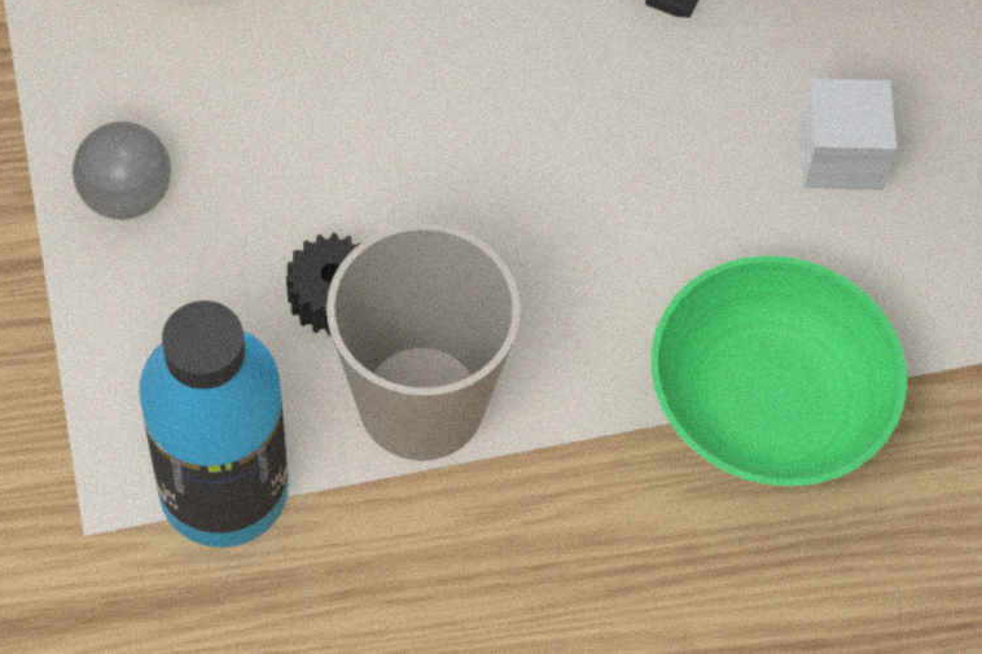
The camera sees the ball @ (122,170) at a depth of 1.067 meters.
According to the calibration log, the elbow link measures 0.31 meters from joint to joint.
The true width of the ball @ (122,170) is 0.041 meters.
